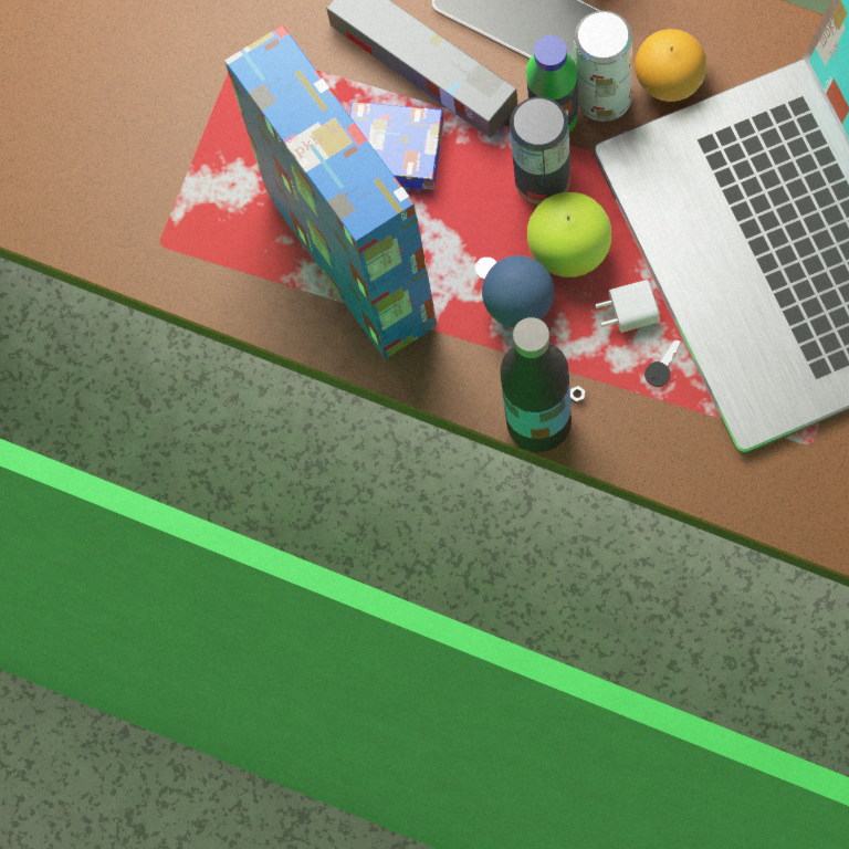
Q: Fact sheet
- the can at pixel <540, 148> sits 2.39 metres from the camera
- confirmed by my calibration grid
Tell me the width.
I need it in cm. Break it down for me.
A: Depth = 239.0 cm (as stated)
Endpoints: (511, 152), (569, 147)
Apparent size = √((569 - 511)² + (152 - 147)²) = 58 px
Focal length ≈ 2630 px
True size = depth · apparent size / focal length = 239.0 · 58 / 2630 = 5.3 cm
